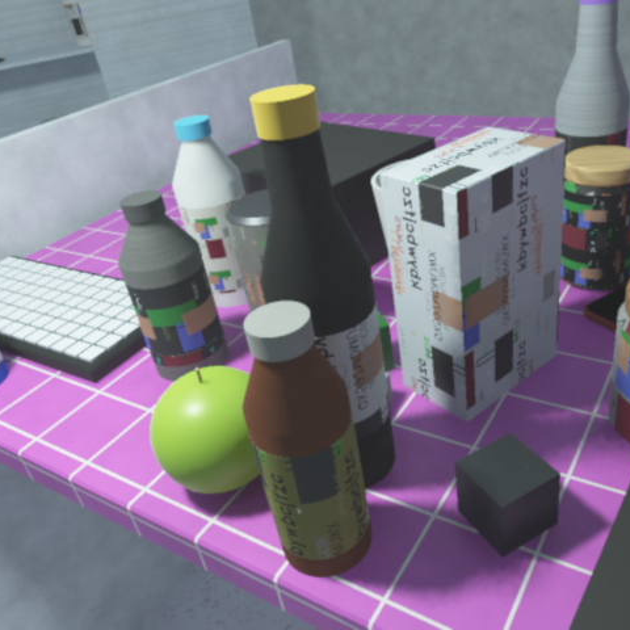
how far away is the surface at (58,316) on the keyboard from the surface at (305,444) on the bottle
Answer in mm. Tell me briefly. It's about 406 mm.
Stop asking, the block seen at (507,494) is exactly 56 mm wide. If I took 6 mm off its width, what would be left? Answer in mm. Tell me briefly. Going by the figure you gave, it's 50 mm.
